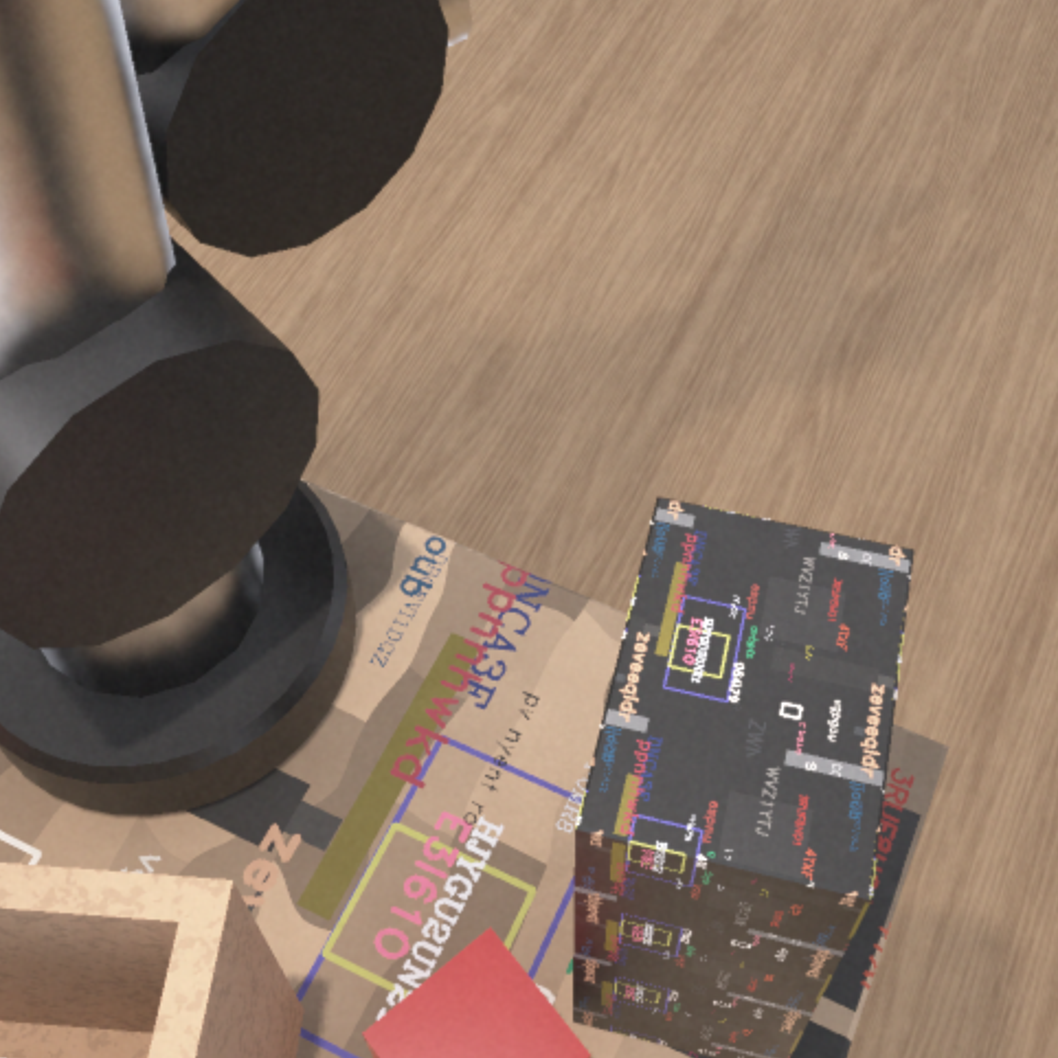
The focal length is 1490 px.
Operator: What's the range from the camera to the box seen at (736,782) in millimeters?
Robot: Roughly 323 mm.
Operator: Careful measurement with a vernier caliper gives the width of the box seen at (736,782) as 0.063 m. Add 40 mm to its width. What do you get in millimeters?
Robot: It works out to 103 mm.
